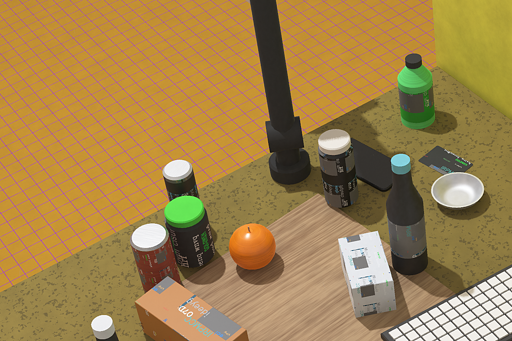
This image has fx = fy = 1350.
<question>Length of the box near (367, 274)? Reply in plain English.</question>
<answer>Estimated 0.14 metres.</answer>
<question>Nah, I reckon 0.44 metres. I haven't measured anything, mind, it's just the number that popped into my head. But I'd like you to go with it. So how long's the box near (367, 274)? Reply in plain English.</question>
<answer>Roughly 0.14 metres at its longest.</answer>
